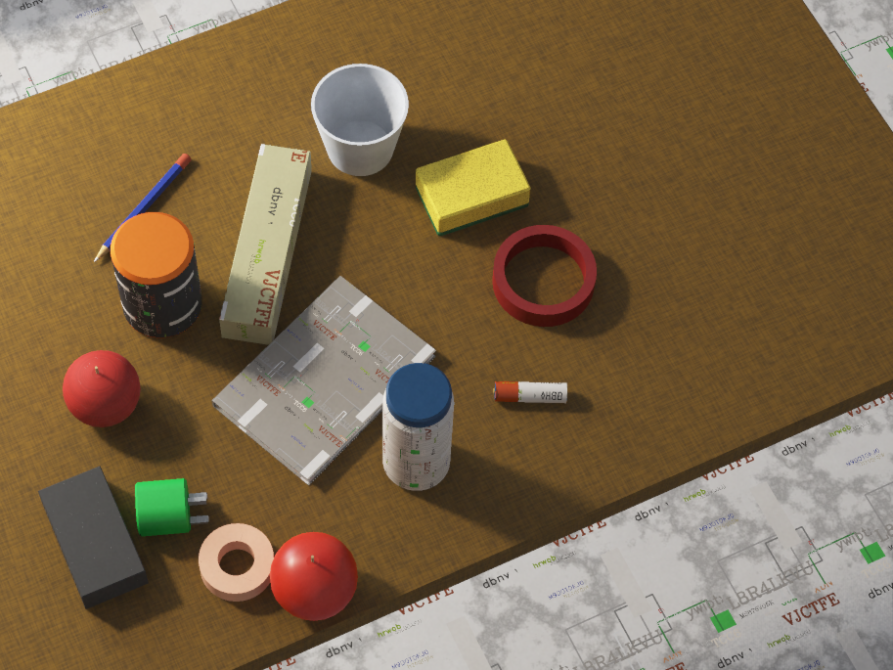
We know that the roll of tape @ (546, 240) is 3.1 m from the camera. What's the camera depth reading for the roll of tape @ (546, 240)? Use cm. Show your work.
Depth ≈ 310.0 cm (given)
So the depth is 310.0 cm.
